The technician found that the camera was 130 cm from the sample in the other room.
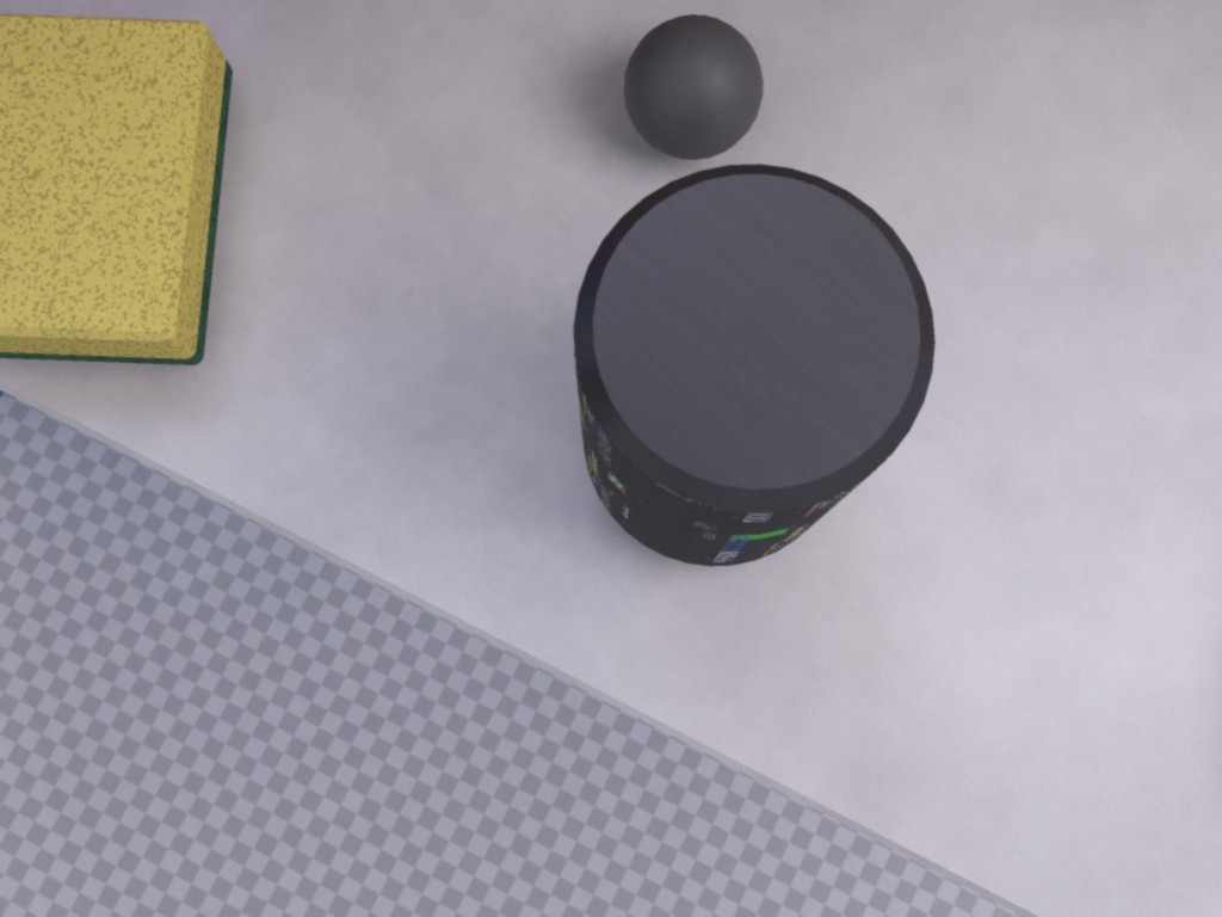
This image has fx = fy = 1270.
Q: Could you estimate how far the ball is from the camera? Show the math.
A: Actual size: about 3.8 cm
Edges: (624, 87), (763, 87)
Size in the image = 763 - 624 = 139 px
Depth = focal length * actual size / size in the image = 1270 * 3.8 / 139 = 34.7 cm
